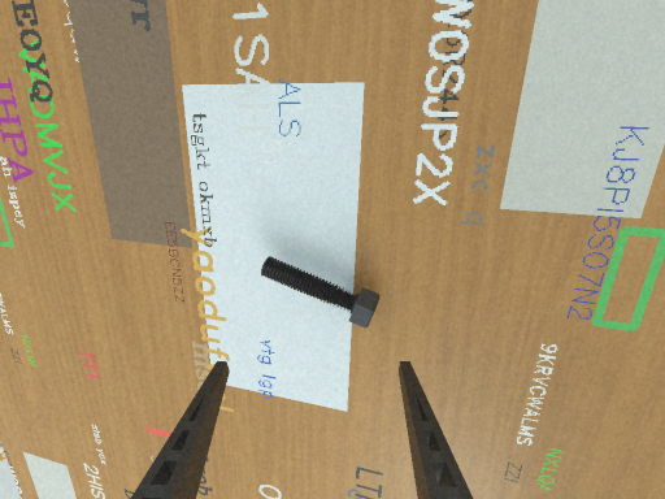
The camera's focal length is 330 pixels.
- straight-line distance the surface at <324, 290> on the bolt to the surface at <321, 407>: 3.5 inches
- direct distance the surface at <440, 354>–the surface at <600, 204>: 4 inches
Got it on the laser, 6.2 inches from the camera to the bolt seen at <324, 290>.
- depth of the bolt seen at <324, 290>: 6.2 inches
